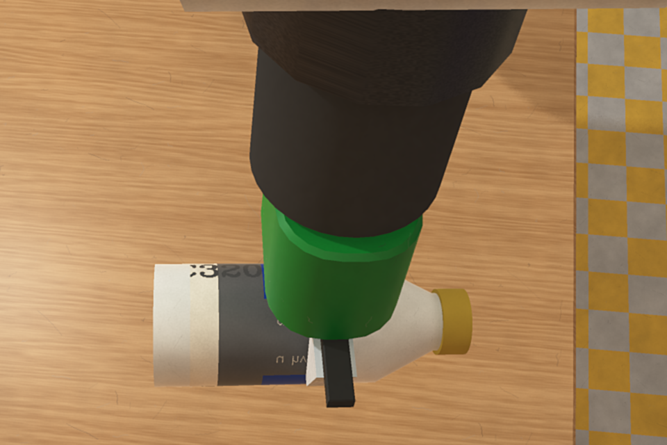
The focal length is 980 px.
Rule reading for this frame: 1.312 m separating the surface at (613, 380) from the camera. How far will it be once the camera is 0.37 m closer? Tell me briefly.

Going by the figure you gave, it's 0.942 m.

